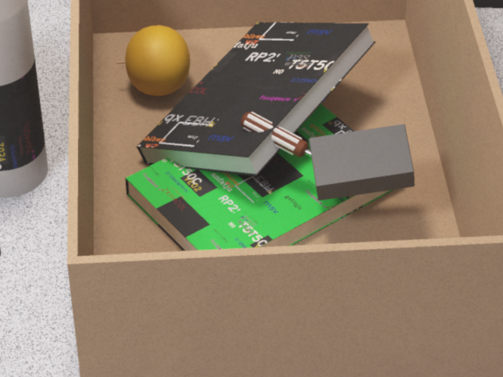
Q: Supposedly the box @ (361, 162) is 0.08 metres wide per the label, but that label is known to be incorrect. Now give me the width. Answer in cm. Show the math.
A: Depth ~ 145.1 cm
Edges: (357, 131), (366, 193)
Size in pixels = sqrt((366 - 357)**2 + (193 - 131)**2) = 63 px
Focal length ~ 1430 px
Physical size = depth * size in pixels / focal length = 145.1 * 63 / 1430 = 6.4 cm
